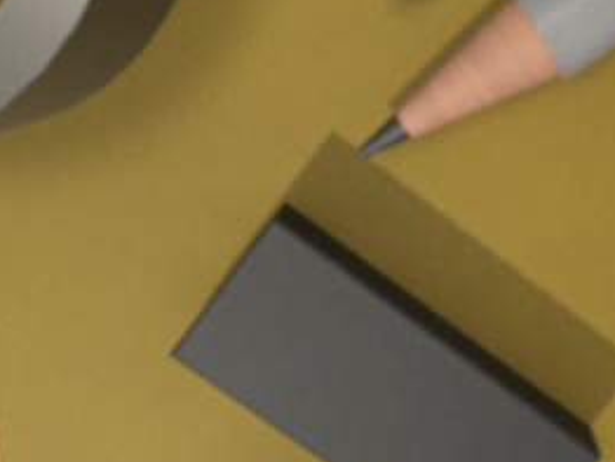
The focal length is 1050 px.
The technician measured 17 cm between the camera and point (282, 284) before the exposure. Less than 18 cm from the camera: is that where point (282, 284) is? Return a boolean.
true
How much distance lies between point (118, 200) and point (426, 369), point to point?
~6 cm
